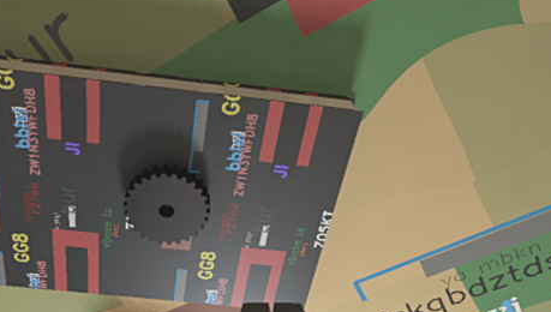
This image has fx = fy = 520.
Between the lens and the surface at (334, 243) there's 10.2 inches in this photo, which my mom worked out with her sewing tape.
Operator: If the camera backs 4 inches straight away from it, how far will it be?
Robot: 14.2 inches
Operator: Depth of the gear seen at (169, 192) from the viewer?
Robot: 8.3 inches
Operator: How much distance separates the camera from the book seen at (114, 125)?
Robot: 7.9 inches
